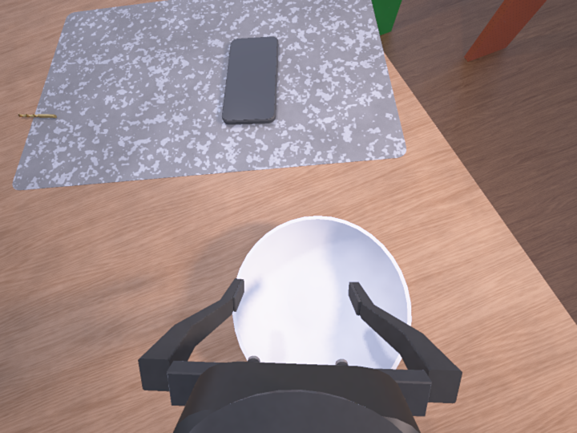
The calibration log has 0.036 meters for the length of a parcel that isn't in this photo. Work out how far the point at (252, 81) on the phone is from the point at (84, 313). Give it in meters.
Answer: Approximately 0.352 meters
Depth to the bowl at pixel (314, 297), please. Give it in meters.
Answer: Approximately 0.23 meters
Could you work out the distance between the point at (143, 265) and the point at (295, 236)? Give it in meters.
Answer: Approximately 0.182 meters
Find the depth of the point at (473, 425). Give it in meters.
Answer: Approximately 0.195 meters
